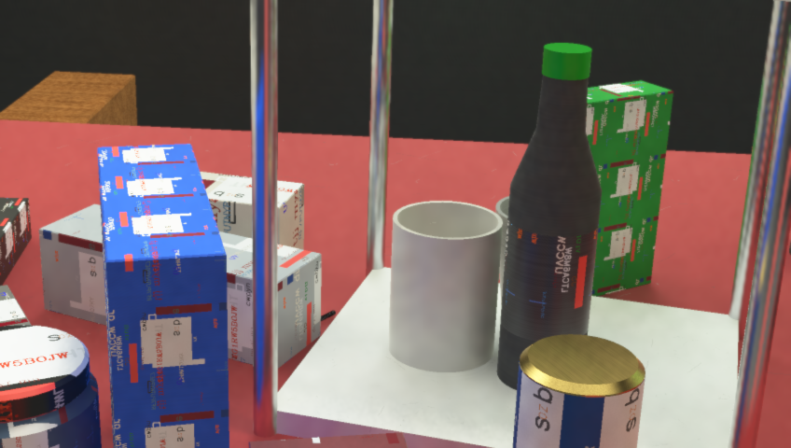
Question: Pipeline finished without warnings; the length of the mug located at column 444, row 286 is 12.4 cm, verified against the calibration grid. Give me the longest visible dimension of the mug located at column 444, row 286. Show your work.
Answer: Physical span = 12.4 cm (your figure)
No estimate is needed, so the answer is 12.4 cm.
